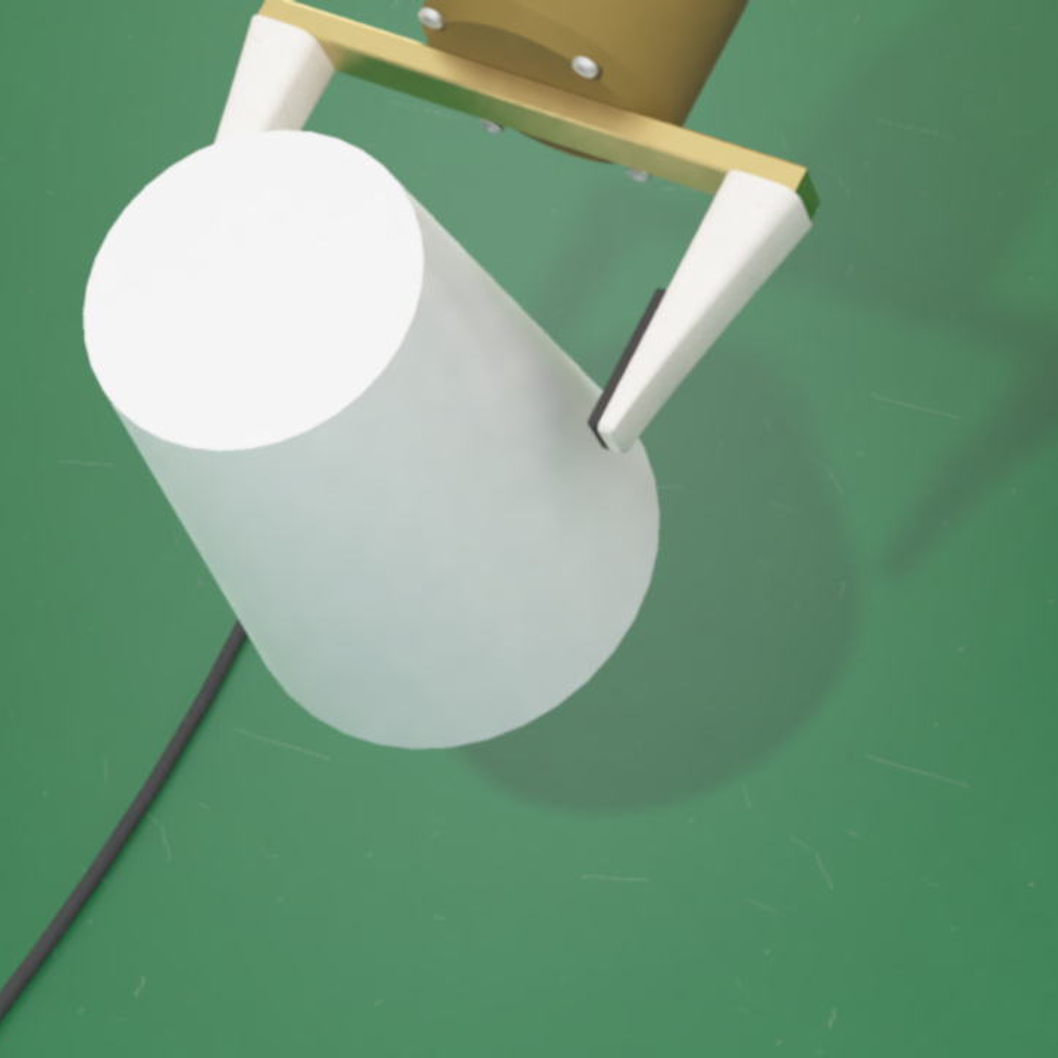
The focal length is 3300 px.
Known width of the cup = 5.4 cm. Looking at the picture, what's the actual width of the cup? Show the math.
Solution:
Actual size ≈ 5.4 cm (from the question)
No estimate is needed, so the answer is 5.4 cm.
